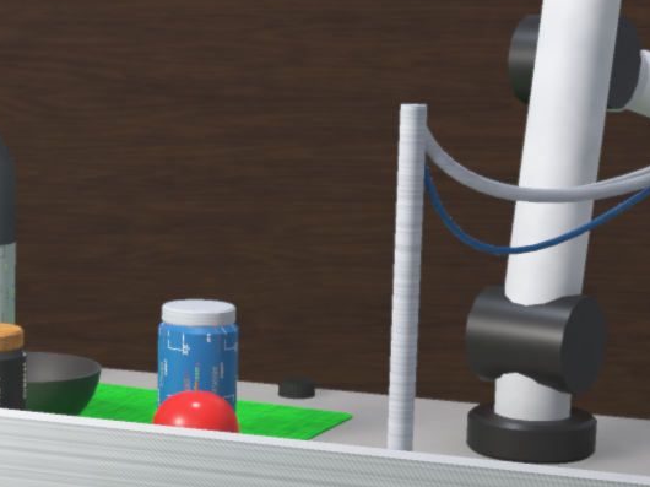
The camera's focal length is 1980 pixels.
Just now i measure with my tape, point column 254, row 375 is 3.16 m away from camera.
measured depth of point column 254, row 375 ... 3.16 m.
